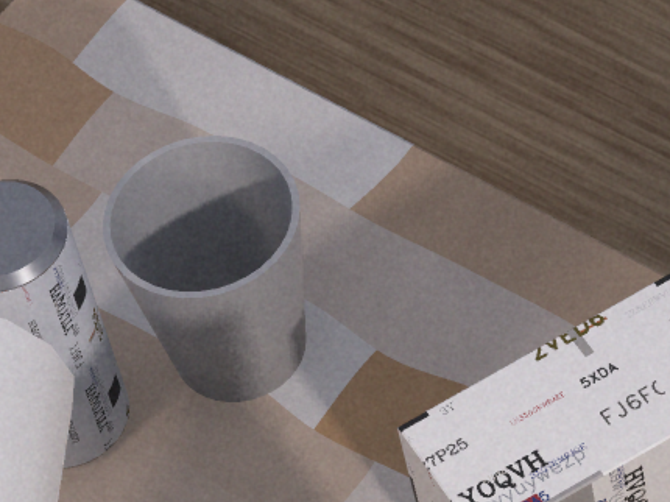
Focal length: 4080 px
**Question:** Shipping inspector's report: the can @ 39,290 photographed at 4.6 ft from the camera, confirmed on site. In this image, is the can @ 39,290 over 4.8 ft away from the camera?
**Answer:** no

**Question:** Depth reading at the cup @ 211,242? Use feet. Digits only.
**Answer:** 4.9

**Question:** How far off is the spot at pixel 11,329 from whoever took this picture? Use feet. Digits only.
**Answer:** 4.3

